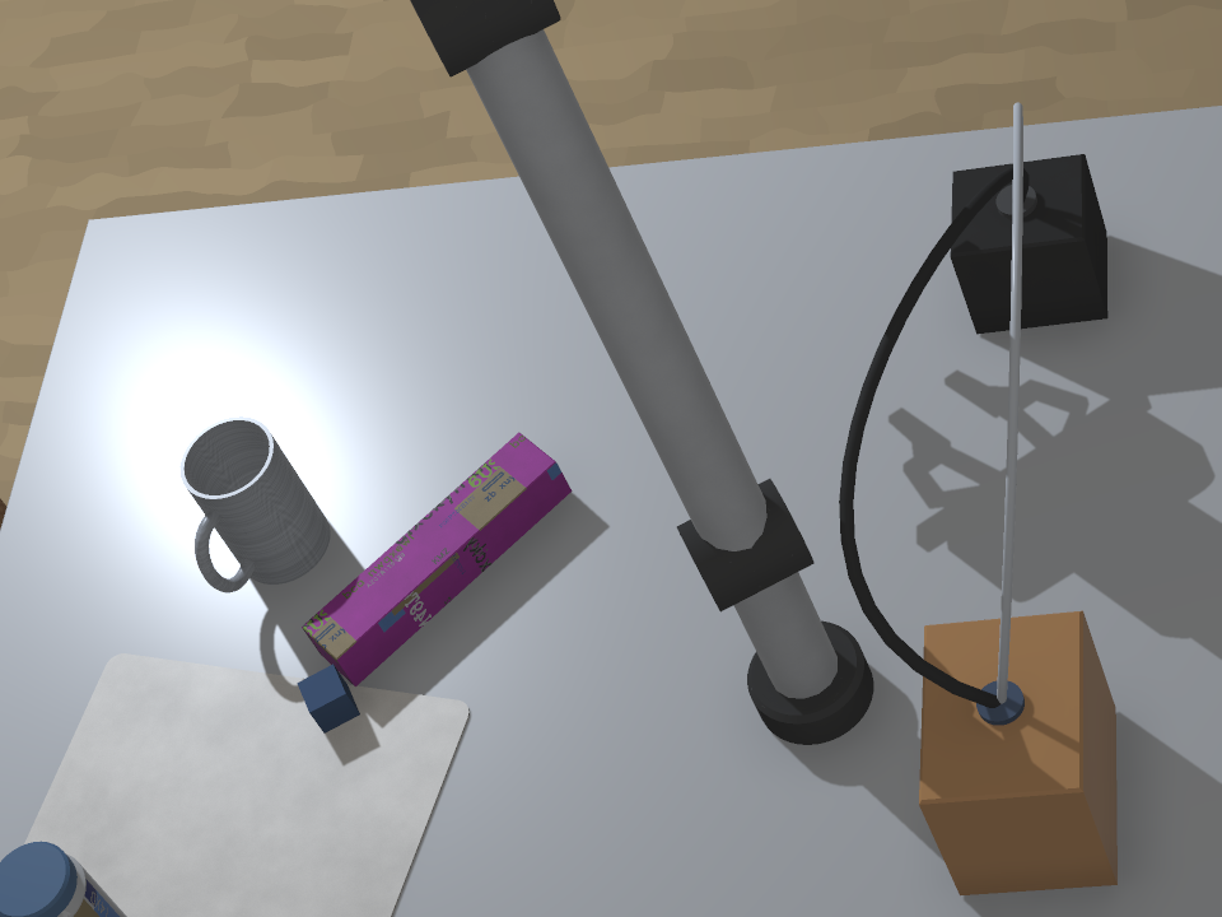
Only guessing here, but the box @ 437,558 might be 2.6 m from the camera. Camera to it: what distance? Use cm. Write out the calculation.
True span ≈ 21.0 cm
Edges: (326, 659), (549, 457)
Apparent span = √((549 − 326)² + (659 − 457)²) = 301 px
Focal length ≈ 3180 px
Distance = focal length × true span ÷ apparent span = 3180 × 21.0 ÷ 301 = 221.9 cm
